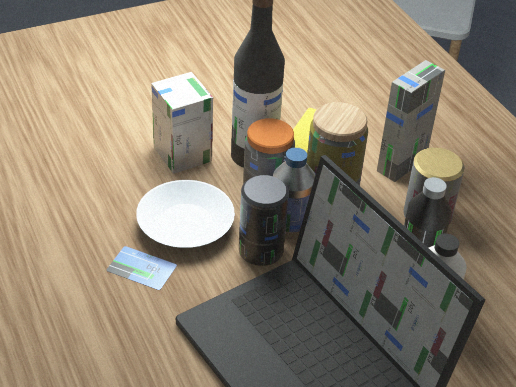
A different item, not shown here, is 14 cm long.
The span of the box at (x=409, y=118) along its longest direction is 19 cm.
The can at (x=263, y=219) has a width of 6 cm.
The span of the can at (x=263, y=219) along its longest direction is 13 cm.
